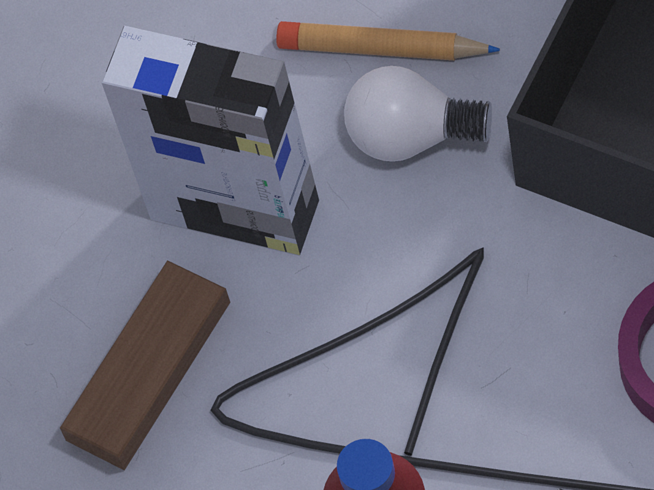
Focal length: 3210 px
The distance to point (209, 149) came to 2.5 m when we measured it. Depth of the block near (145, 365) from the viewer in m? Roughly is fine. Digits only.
2.6
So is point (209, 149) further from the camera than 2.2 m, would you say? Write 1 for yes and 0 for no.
1
